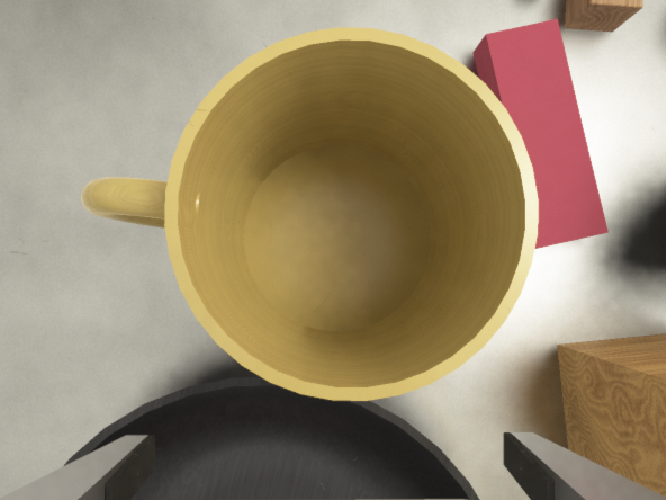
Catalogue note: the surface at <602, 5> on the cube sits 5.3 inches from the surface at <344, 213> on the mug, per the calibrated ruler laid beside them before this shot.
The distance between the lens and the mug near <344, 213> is 8.5 inches.
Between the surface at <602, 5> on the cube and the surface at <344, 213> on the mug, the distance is 5.3 inches.
